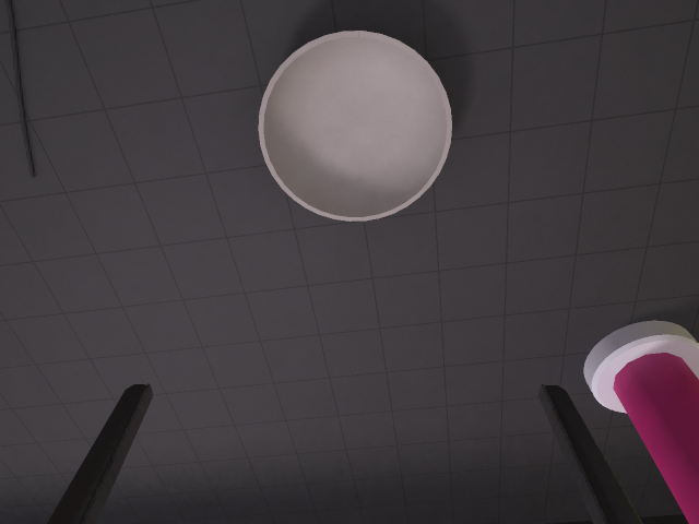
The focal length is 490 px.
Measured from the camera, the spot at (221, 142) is 31.9cm away.
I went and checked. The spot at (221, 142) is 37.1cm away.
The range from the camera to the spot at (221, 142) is 37.1cm.
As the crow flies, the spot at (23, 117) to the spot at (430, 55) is 29.7cm.
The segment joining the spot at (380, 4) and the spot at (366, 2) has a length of 0.9cm.
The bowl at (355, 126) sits 35.8cm from the camera.
